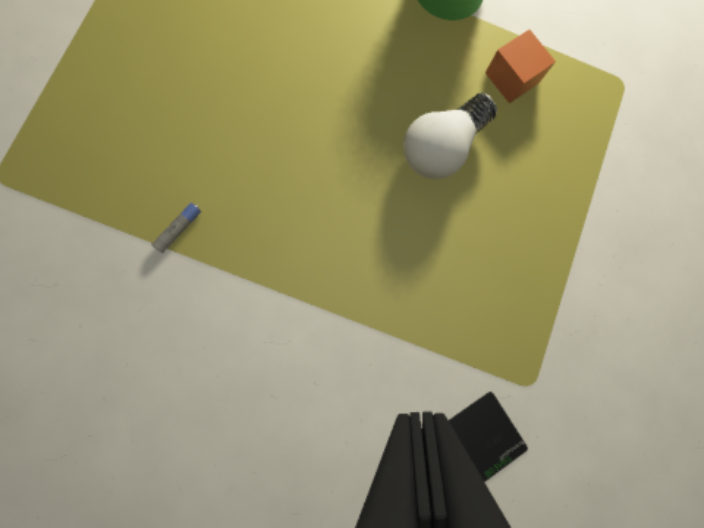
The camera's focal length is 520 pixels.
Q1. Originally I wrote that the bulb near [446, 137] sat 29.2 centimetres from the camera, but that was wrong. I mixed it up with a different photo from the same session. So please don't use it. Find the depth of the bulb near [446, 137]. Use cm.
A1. 39.1

